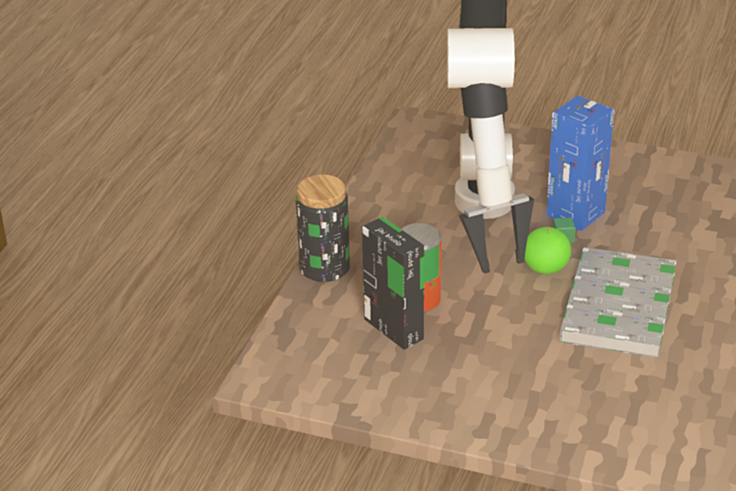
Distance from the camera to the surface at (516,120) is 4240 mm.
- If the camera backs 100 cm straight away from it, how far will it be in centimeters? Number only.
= 524
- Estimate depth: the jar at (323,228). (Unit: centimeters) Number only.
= 228
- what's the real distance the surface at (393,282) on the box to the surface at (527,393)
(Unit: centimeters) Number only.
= 24
